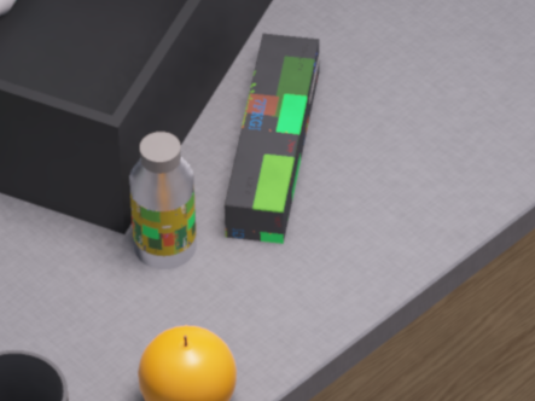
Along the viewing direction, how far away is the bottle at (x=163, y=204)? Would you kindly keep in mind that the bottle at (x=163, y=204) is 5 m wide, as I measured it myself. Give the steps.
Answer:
5 m can't be right, so I'll go by the picture.
Real size ≈ 4.7 cm
Edge pixels: (130, 202), (193, 199)
Size in the image = √((193 - 130)² + (202 - 199)²) = 63 px
Focal length ≈ 4110 px
Distance = focal length · real size / size in the image = 4110 · 4.7 / 63 = 306.6 cm
